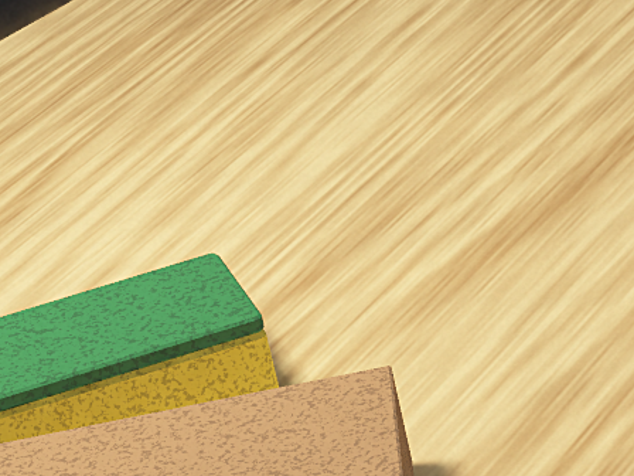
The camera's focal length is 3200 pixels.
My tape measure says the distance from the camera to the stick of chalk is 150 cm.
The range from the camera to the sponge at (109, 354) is 108 cm.
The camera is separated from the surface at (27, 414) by 107.2 cm.
